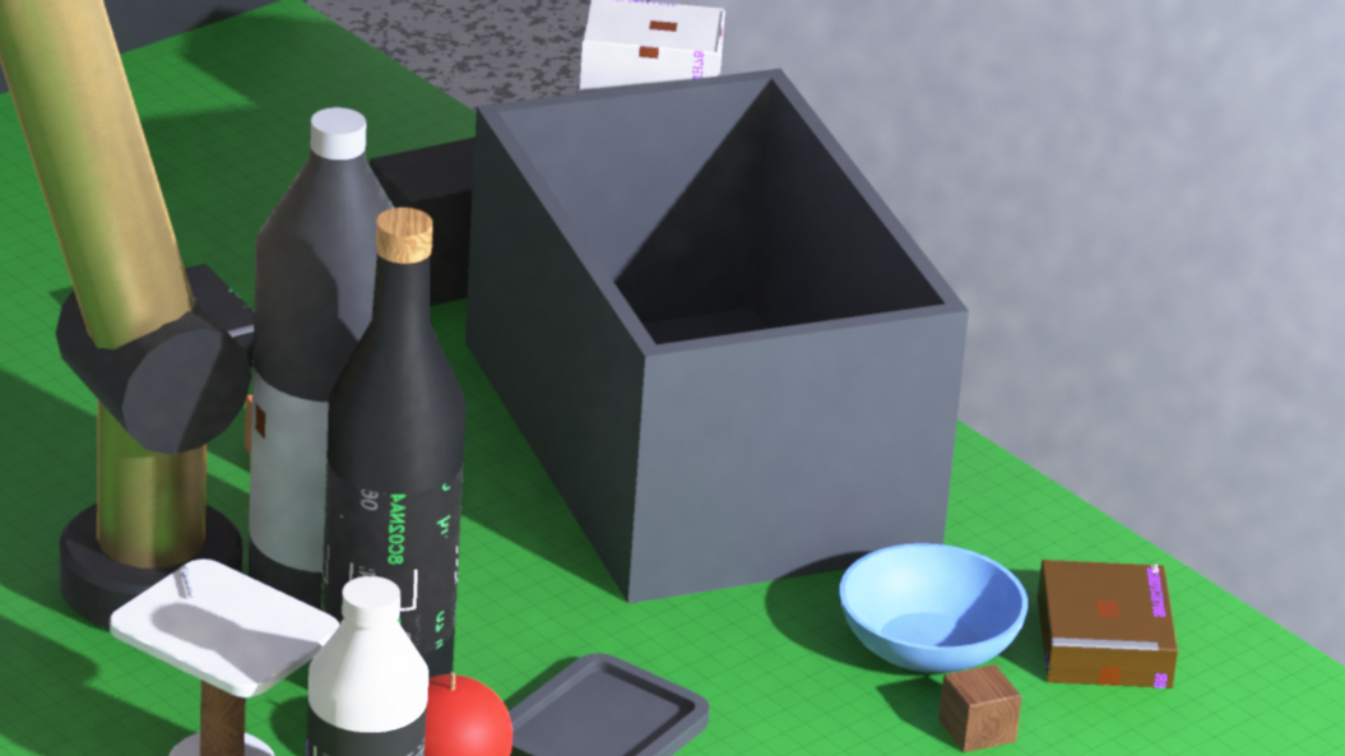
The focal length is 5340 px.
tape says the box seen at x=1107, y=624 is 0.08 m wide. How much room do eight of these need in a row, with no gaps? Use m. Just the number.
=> 0.64
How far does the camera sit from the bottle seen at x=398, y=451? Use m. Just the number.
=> 3.03
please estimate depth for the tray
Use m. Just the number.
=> 3.13
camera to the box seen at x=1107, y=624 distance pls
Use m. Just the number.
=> 3.21
